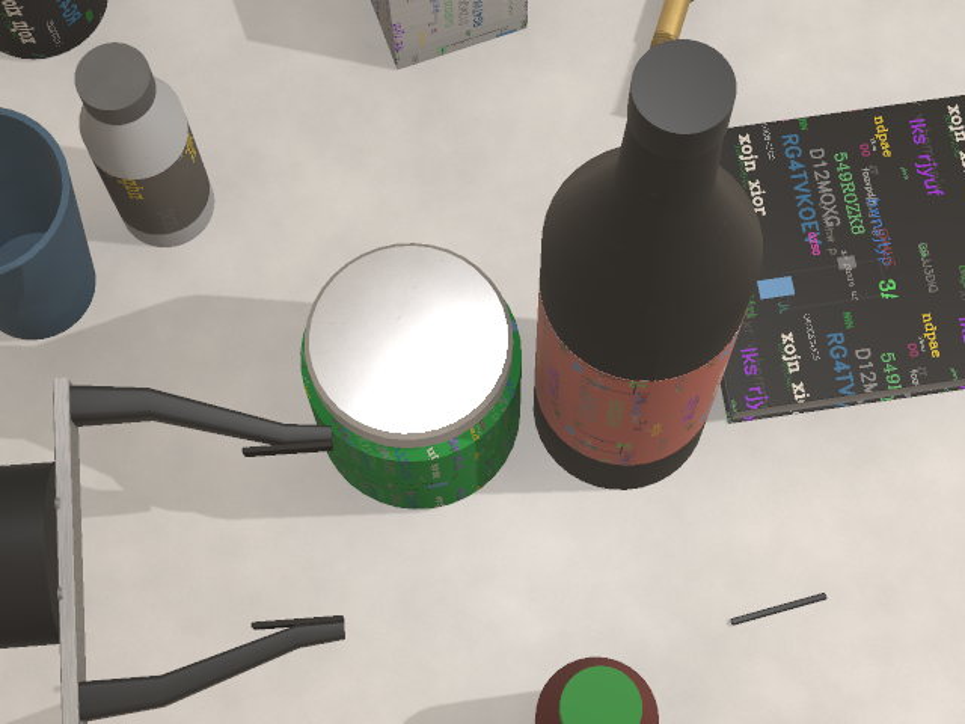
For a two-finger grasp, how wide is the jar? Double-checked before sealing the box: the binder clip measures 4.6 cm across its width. 8.6 cm
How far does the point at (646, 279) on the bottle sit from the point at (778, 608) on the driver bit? 23.3 cm
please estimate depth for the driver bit 76.2 cm
